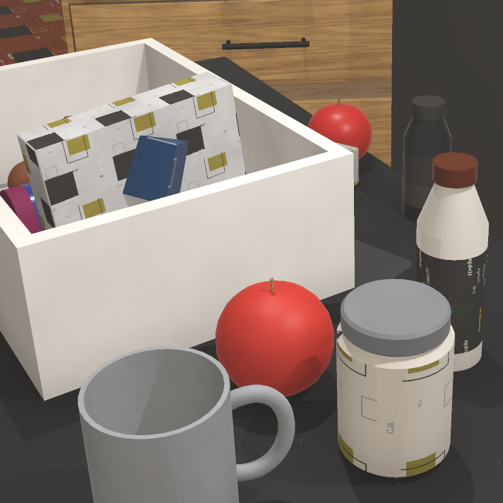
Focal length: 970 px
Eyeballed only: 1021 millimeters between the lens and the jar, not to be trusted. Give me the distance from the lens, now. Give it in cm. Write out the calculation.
Actual span: about 6.8 cm
Edge pixels: (337, 378), (452, 378)
Span in pixels = 452 - 337 = 115 px
Depth = focal length * actual span / span in pixels = 970 * 6.8 / 115 = 57.4 cm
